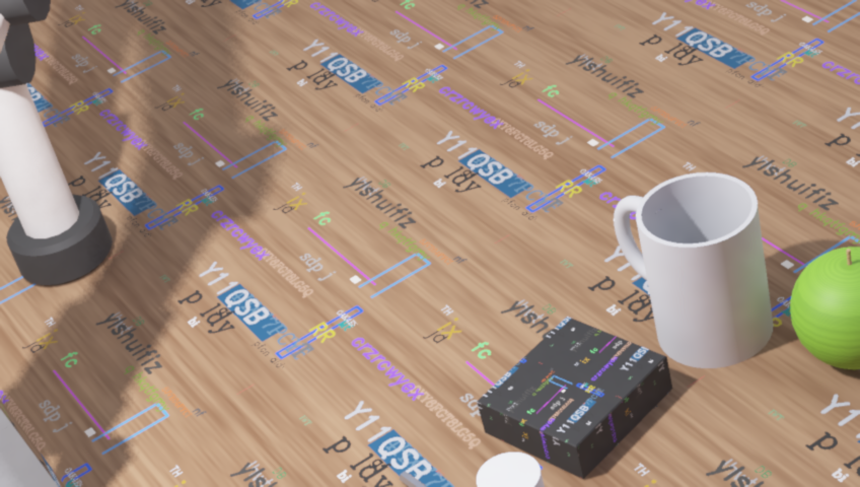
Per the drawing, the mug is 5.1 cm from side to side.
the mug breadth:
5.1 cm
